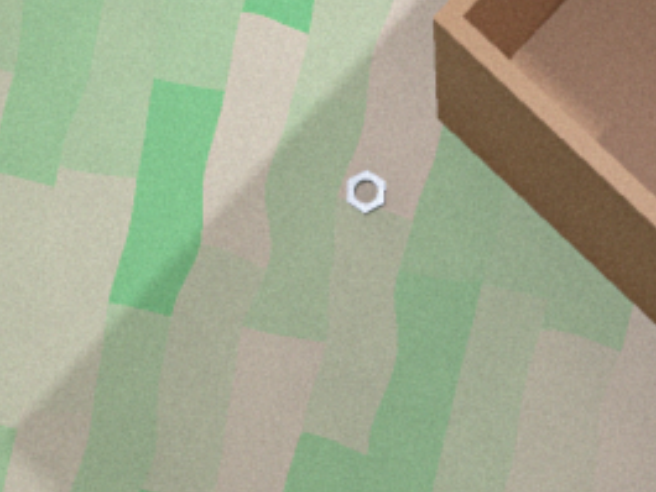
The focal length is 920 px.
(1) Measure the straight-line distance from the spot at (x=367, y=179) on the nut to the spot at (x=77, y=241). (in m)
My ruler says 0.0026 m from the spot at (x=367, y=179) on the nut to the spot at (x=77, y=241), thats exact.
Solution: Roughly 0.081 m. The 0.0026 m figure must have the wrong number or unit.
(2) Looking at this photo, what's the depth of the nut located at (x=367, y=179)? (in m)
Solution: Approximately 0.245 m
